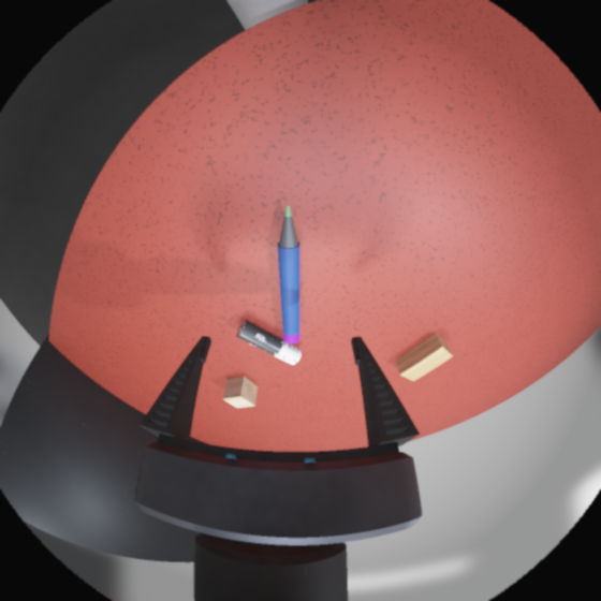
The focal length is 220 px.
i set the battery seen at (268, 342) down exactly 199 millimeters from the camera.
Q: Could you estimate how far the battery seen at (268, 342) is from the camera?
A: 199 millimeters
